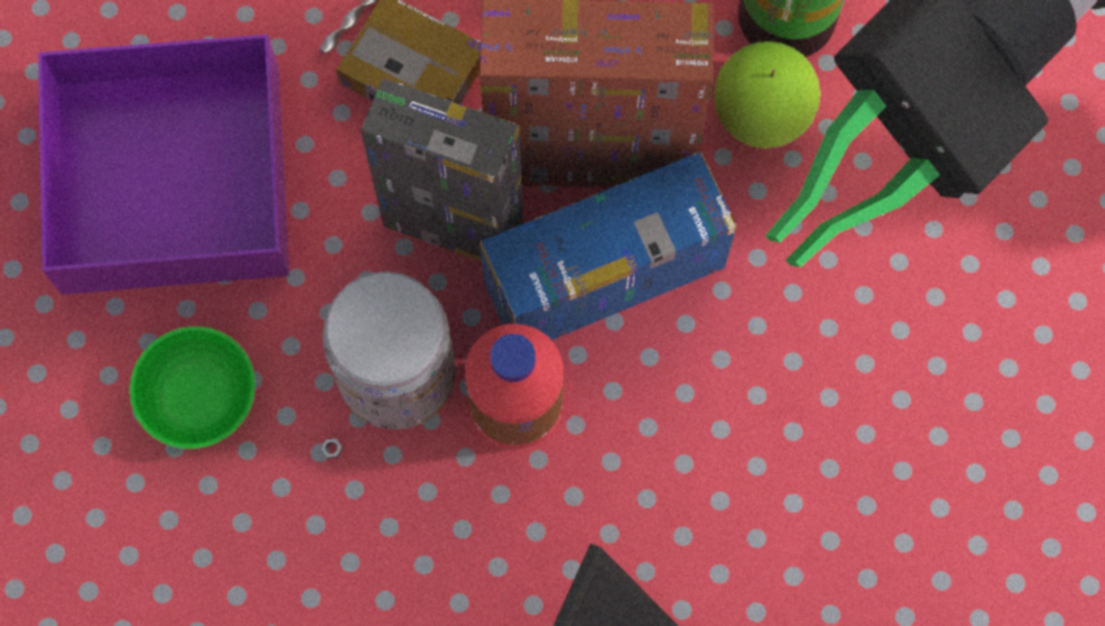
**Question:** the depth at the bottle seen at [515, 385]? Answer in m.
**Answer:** ~1.36 m

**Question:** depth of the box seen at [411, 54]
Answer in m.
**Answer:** ~1.52 m

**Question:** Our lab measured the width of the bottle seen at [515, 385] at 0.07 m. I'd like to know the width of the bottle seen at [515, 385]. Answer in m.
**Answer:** 0.07 m

